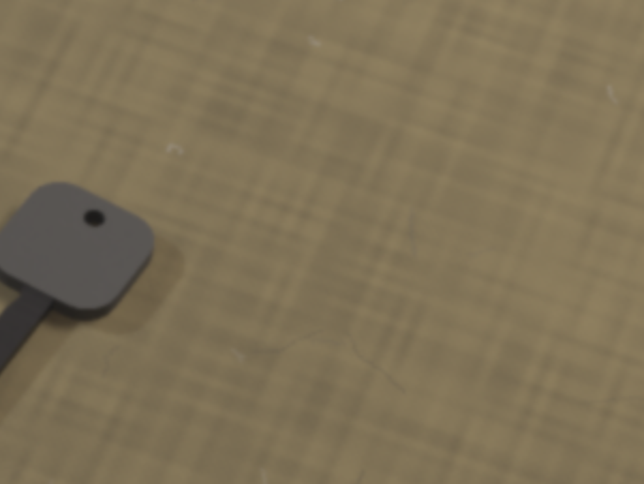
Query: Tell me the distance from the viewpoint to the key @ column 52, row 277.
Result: The range from the camera to the key @ column 52, row 277 is 0.769 metres.
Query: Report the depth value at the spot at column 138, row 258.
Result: Measured from the camera, the spot at column 138, row 258 is 0.774 metres away.
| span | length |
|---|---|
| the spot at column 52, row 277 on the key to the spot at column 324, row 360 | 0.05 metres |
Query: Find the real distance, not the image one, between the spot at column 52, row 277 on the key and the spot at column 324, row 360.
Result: From the spot at column 52, row 277 on the key to the spot at column 324, row 360 it is 0.05 metres.
